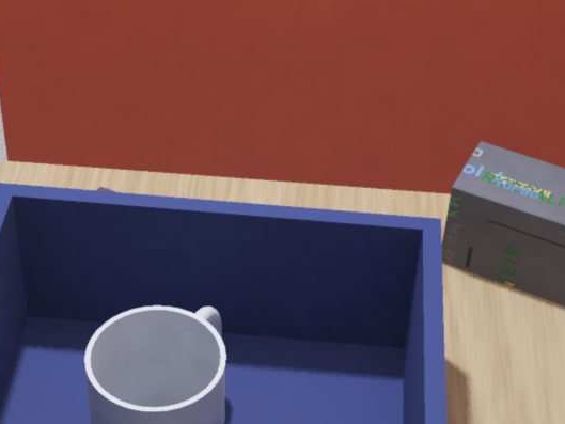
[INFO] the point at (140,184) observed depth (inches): 41.3
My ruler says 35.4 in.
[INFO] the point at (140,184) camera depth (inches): 35.4
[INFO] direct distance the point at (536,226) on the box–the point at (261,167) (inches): 19.2
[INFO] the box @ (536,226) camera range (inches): 31.4
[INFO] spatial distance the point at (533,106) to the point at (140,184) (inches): 17.3
